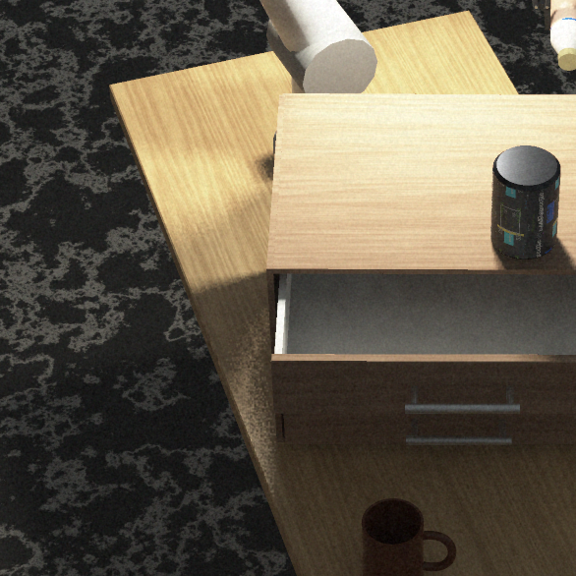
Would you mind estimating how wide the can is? About 0.07 metres.
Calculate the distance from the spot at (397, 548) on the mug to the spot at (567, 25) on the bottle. About 0.91 metres.
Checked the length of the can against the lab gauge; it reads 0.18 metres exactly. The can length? 0.18 metres.
